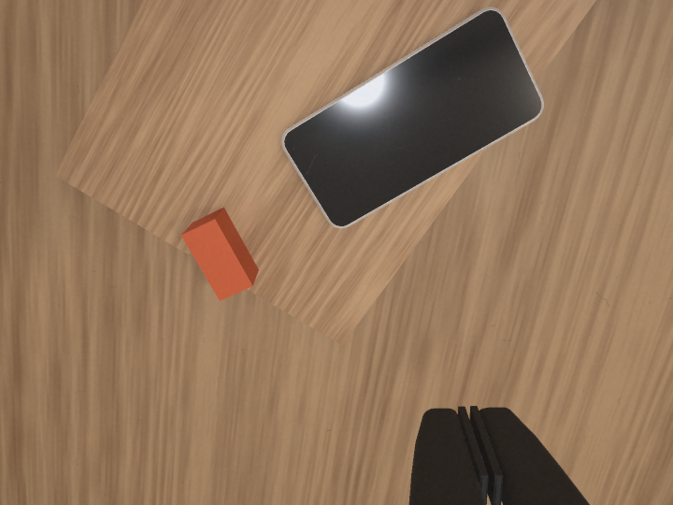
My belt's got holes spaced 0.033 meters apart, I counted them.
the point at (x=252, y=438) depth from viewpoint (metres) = 0.446
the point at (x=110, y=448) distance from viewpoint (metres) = 0.449
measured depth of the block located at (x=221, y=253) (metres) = 0.363
